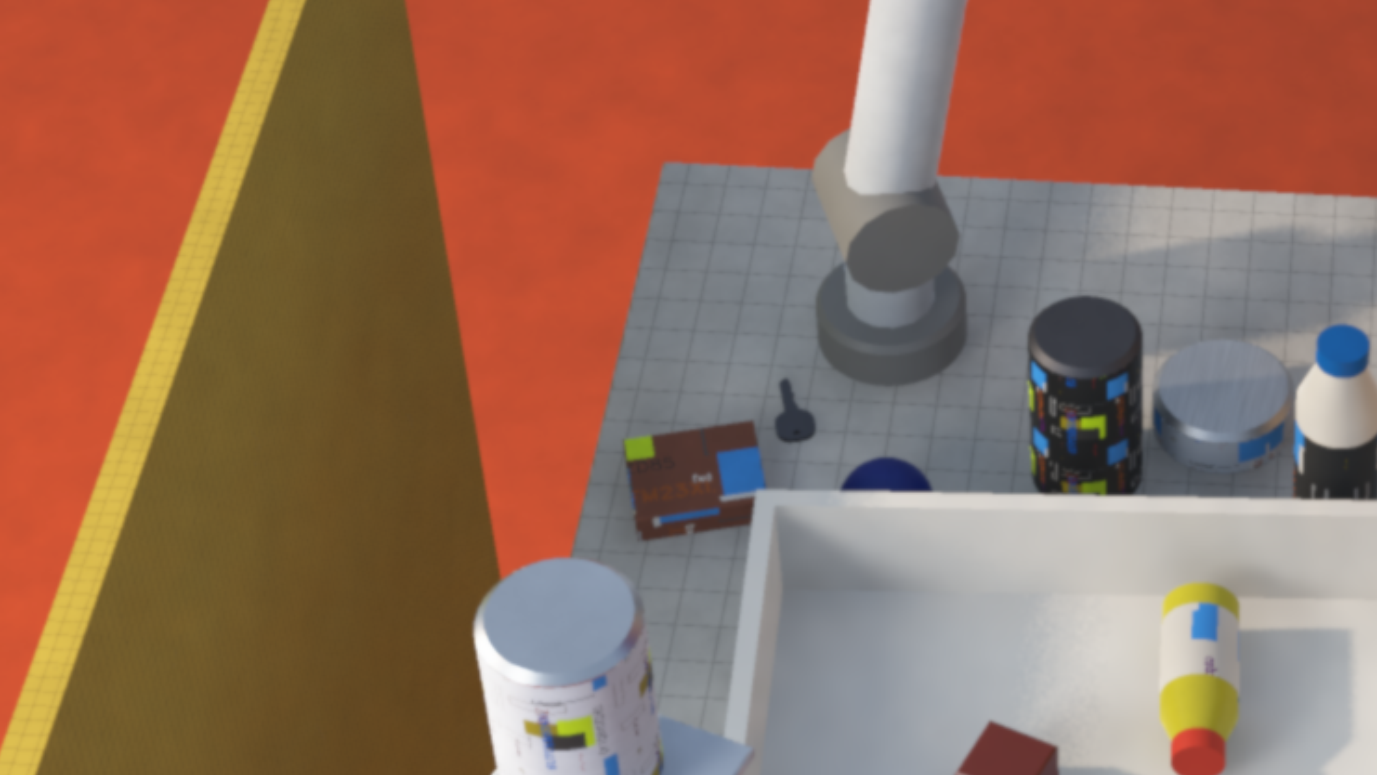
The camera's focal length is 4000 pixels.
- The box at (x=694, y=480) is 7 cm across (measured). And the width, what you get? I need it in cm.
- From what you told me, 7 cm.
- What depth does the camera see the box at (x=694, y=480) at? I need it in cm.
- The camera is 211 cm from the box at (x=694, y=480).
